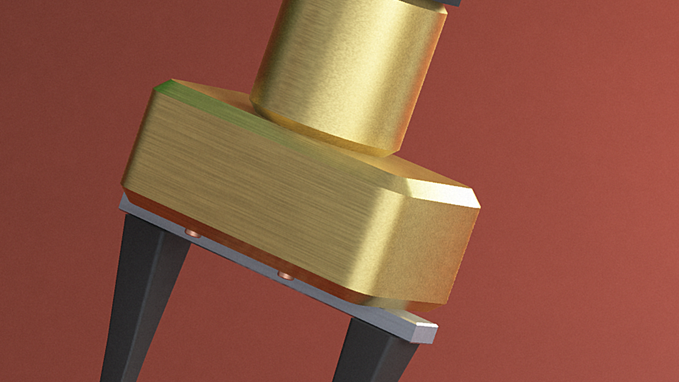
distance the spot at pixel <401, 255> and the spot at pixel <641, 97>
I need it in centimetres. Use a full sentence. The Euclidean distance from the spot at pixel <401, 255> to the spot at pixel <641, 97> measures 84.4 centimetres.
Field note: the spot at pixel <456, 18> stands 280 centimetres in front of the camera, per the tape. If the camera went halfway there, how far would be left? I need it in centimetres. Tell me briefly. It works out to 140 centimetres.
